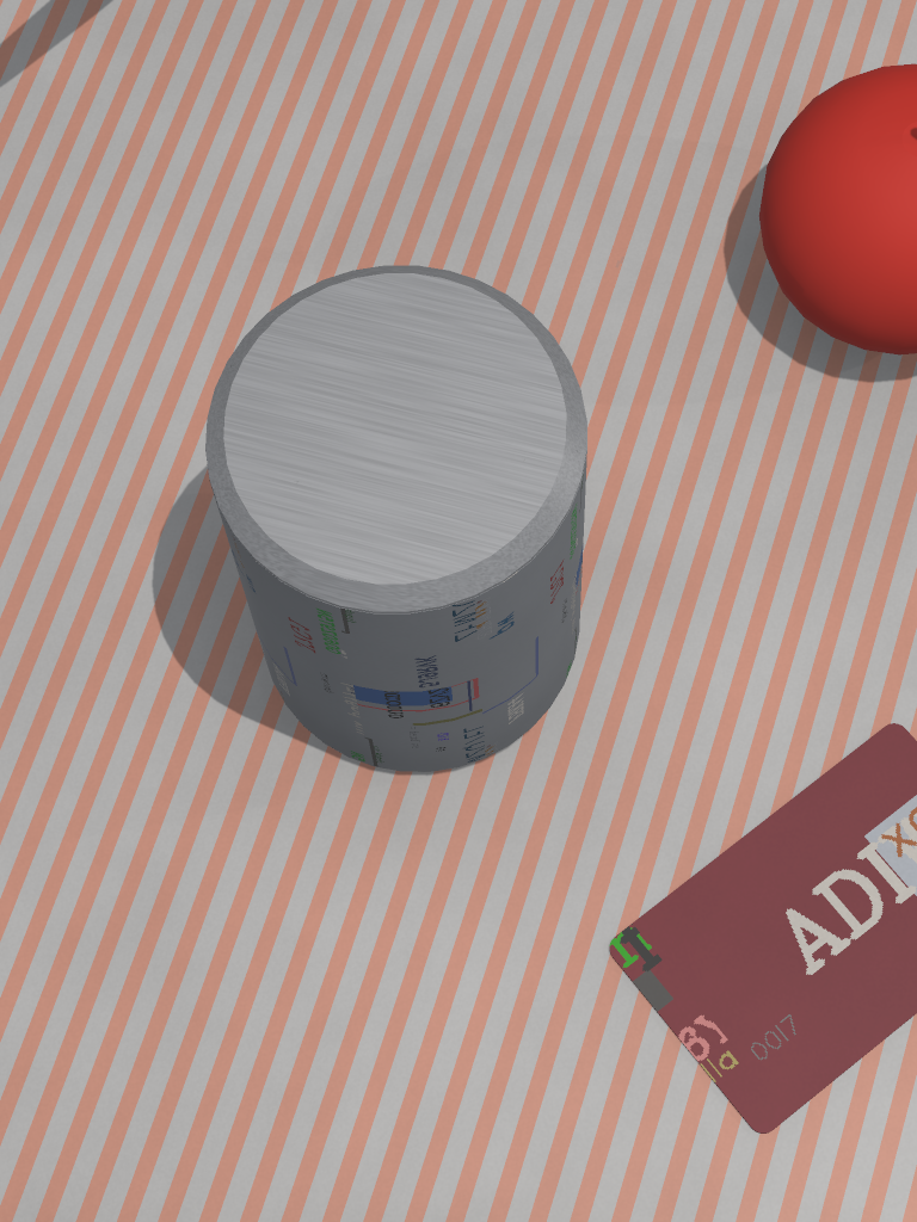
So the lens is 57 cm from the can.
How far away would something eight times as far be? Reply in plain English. It works out to 456 cm.
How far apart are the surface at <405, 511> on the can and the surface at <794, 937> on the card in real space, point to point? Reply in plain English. As the crow flies, the surface at <405, 511> on the can to the surface at <794, 937> on the card is 18.3 cm.
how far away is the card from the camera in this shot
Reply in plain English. Relative to the camera, the card sits at a depth of 66.8 cm.
